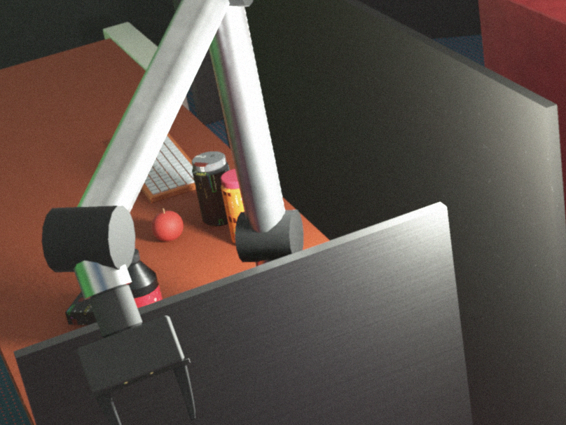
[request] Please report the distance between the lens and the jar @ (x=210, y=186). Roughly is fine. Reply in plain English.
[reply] The camera sees the jar @ (x=210, y=186) at a depth of 2.6 m.
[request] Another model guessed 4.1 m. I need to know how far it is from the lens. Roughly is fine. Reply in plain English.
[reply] Seen from the camera, the jar @ (x=210, y=186) lies at a depth of 2.6 m.
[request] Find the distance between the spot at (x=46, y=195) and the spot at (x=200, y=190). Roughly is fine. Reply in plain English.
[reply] A string stretched from the spot at (x=46, y=195) to the spot at (x=200, y=190) would measure 0.5 m.
